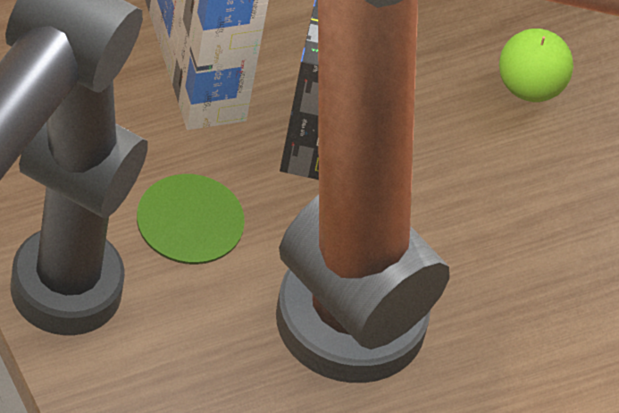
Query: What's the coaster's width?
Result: Maybe 0.1 m.
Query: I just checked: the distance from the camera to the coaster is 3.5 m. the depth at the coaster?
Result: Depth: 3.5 m.
